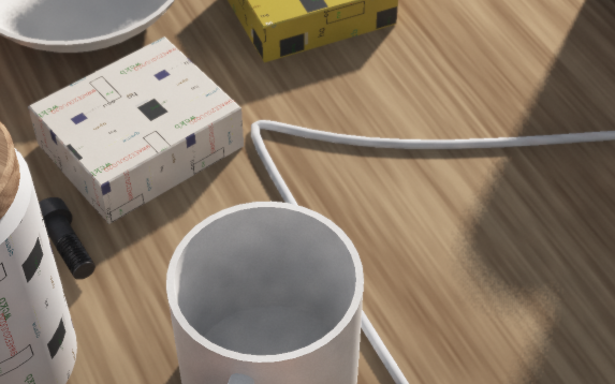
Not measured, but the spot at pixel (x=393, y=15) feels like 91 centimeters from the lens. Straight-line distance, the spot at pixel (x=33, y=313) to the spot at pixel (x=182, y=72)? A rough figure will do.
Around 19 centimeters

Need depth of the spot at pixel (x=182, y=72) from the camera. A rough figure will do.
Around 60 centimeters

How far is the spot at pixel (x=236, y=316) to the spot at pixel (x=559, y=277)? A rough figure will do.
Around 16 centimeters

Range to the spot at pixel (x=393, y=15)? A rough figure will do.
Around 66 centimeters

